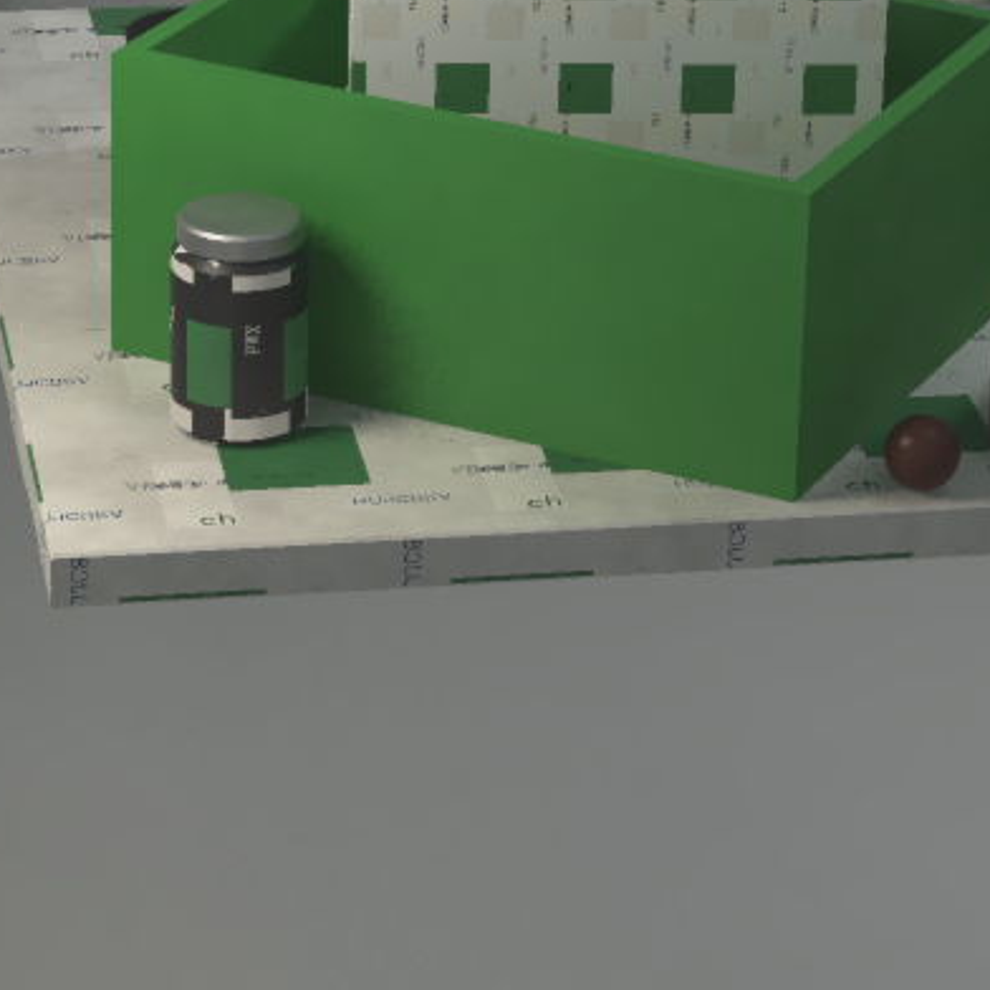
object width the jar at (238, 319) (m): 0.07
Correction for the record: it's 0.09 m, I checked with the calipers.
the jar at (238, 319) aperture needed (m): 0.09
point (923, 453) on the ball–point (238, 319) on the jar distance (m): 0.47
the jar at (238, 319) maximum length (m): 0.17
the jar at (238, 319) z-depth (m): 3.78
